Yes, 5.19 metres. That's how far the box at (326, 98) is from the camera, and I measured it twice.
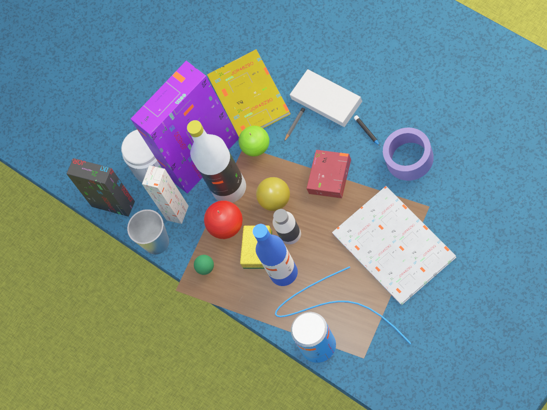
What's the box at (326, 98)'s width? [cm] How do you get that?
Distance: about 519.0 cm (given)
Edge pixels: (317, 113), (333, 83)
Size in pixels = sqrt((333 - 317)^2 + (113 - 83)^2) = 34 px
Focal length: about 1750 px
True size = distance * size in pixels / focal length = 519.0 * 34 / 1750 = 10.1 cm
